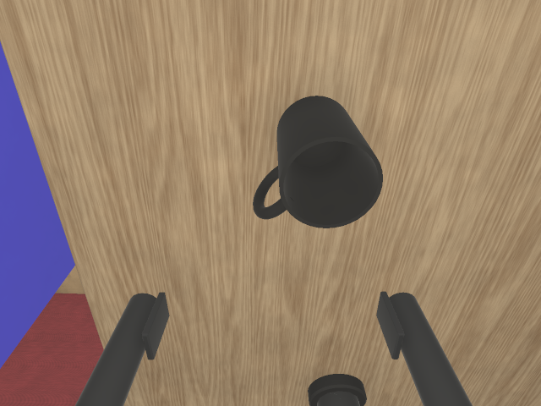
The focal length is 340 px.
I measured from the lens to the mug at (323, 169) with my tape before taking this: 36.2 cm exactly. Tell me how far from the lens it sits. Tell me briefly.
36.2 cm, as you mentioned.
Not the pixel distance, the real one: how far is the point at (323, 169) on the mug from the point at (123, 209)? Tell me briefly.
23.9 cm
